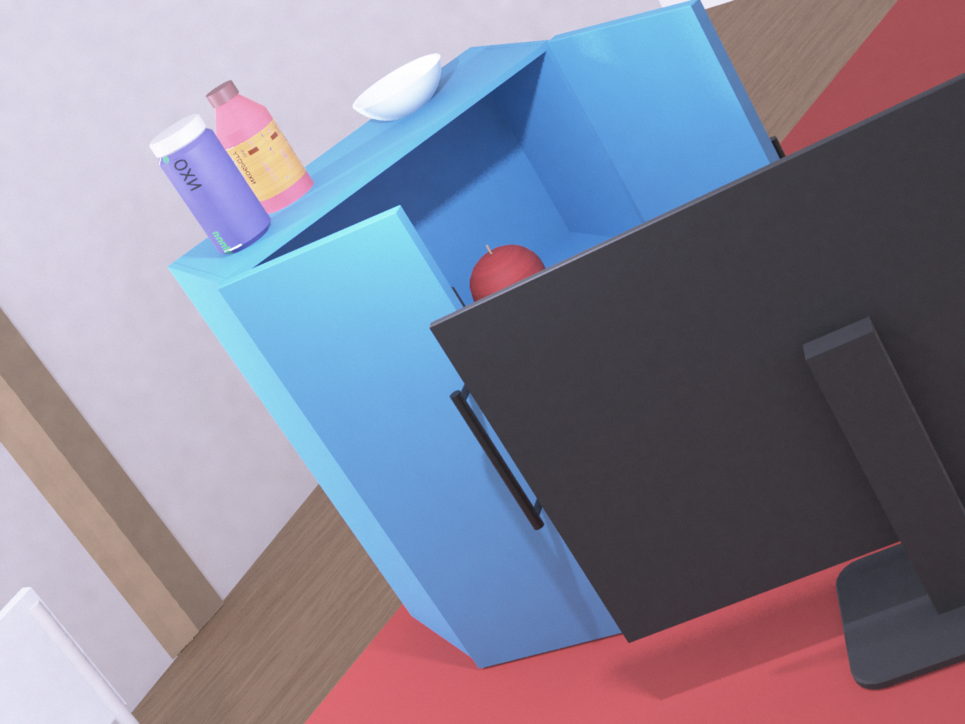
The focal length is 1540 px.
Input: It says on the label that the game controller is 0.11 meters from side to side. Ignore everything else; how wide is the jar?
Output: 0.06 meters
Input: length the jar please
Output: 0.13 meters
